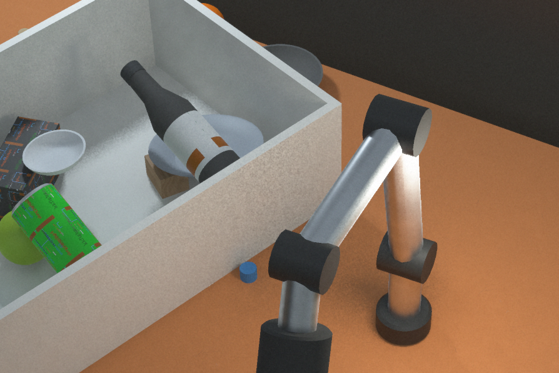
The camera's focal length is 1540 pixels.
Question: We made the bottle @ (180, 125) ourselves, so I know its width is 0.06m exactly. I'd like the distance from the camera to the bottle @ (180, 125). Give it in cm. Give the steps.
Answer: Physical size = 6.0 cm (your figure)
Edges: (157, 134), (190, 104)
Size in pixels = √((190 − 157)² + (134 − 104)²) = 45 px
Depth = focal length × physical size ÷ size in pixels = 1540 × 6.0 ÷ 45 = 205.3 cm
